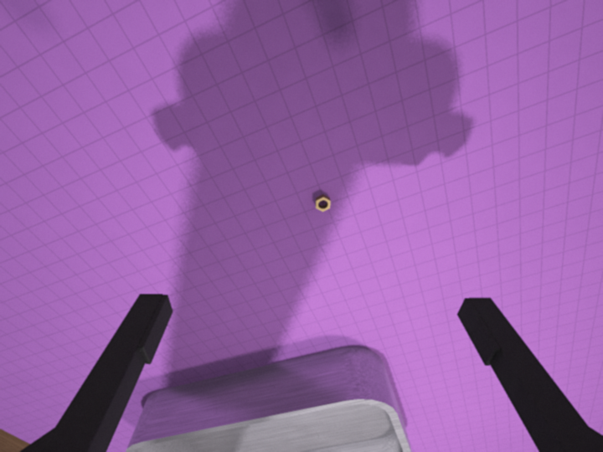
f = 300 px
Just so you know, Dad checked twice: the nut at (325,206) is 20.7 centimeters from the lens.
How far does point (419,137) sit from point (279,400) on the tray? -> approx. 24.6 centimeters
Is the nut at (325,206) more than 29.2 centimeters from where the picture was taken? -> nope
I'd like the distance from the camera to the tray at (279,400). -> approx. 27.1 centimeters
